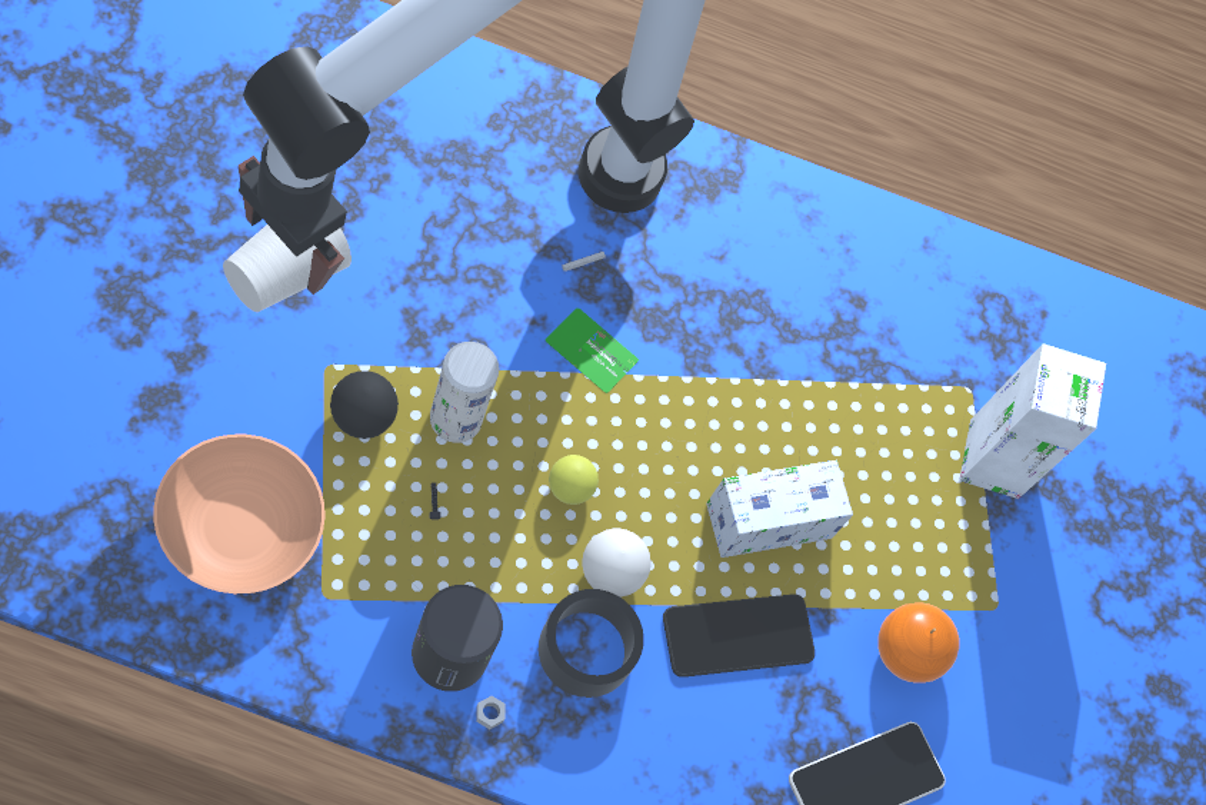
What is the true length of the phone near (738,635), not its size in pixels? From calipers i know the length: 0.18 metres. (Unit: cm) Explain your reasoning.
Real size: about 18.0 cm (as stated)
Answer: 18.0 cm
